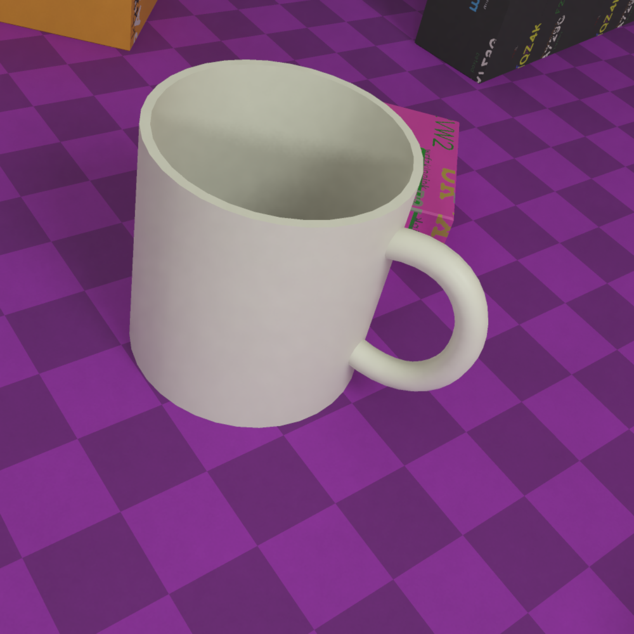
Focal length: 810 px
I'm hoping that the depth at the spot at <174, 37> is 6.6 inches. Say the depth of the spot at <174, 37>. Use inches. 17.4
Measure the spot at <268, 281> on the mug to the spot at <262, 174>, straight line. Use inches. 3.3
